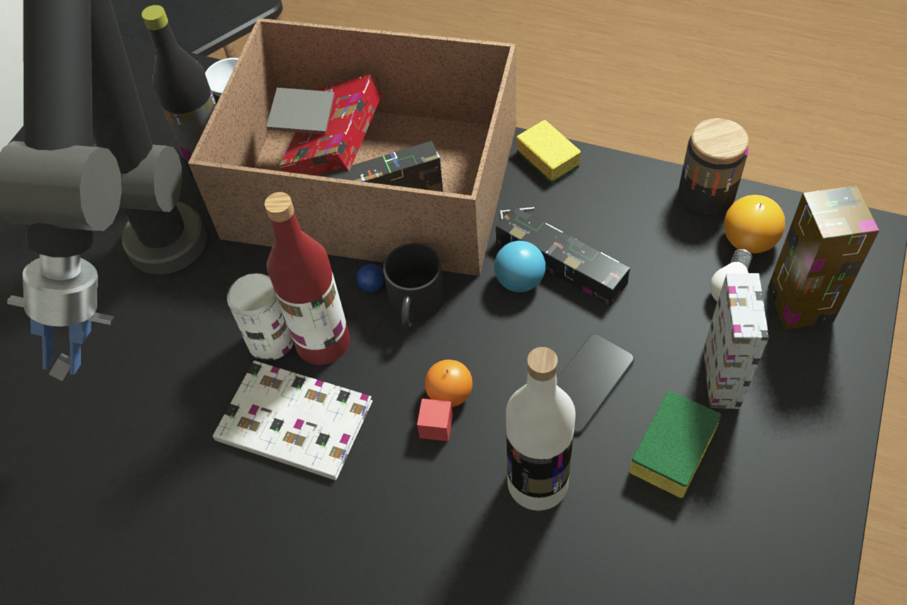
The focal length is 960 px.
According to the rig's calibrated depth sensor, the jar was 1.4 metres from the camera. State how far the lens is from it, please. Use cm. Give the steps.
Distance = 140.0 cm (as stated)
There's nothing to calculate: the depth is 140.0 cm.
